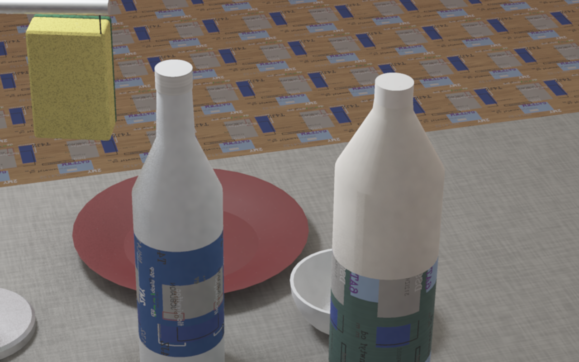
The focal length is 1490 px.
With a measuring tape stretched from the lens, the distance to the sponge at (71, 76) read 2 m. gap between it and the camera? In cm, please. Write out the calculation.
Distance from the camera = 200.0 cm (your figure)
No estimate is needed, so the answer is 200.0 cm.
